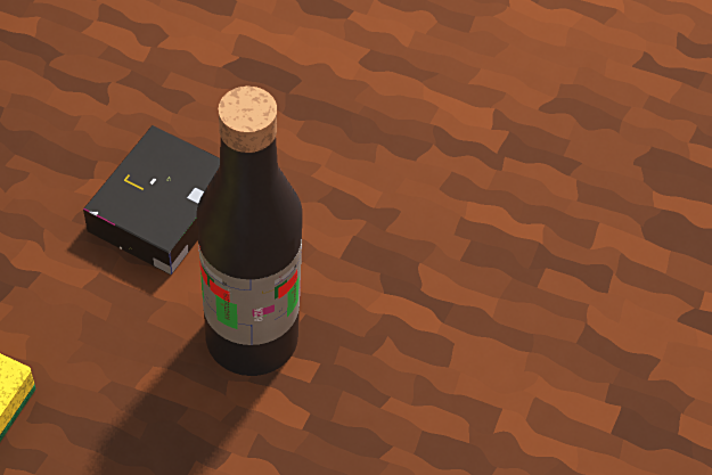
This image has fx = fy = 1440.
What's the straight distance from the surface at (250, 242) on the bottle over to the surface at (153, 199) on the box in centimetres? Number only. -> 17.8
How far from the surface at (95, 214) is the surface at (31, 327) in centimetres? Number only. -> 8.5
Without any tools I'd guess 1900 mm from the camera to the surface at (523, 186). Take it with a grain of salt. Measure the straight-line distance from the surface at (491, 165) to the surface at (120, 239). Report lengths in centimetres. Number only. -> 26.4
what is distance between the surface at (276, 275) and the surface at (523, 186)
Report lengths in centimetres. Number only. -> 25.2
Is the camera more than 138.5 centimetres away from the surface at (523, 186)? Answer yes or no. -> No.
